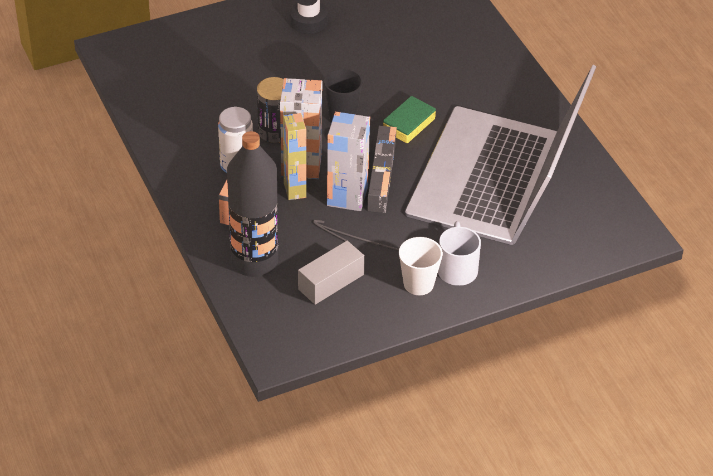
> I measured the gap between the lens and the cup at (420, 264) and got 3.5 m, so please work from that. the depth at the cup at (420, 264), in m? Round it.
3.5 m
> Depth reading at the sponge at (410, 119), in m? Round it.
3.8 m
